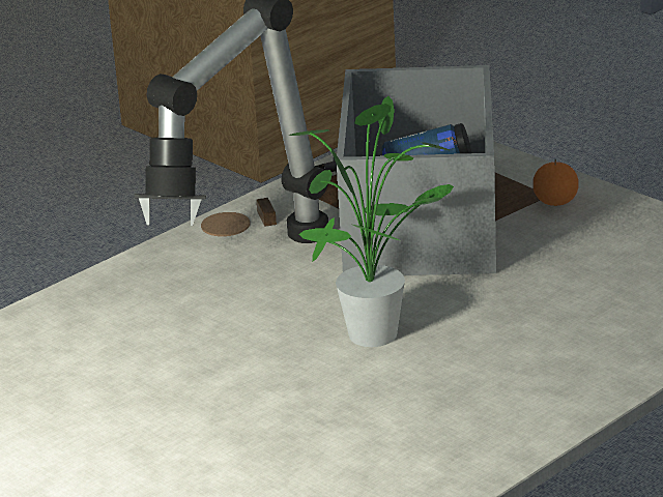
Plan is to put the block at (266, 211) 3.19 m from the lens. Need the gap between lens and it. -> 3.72 m
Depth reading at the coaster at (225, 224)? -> 3.73 m
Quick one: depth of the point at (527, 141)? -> 5.74 m
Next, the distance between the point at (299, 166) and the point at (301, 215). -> 0.1 m
